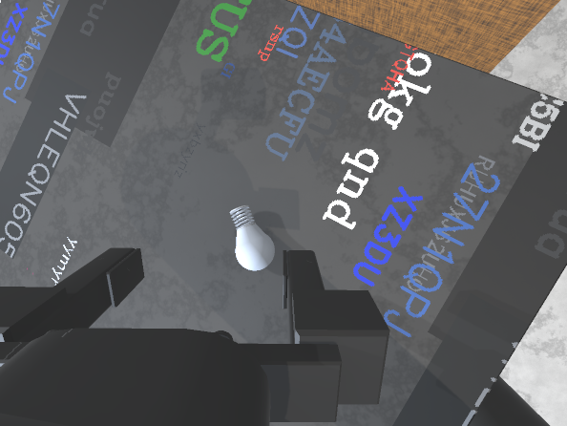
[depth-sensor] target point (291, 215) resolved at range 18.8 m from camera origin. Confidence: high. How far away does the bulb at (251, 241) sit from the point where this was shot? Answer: 16.9 cm
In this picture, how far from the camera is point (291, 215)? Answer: 18.8 m can't be right. It looks like about 18.8 cm.
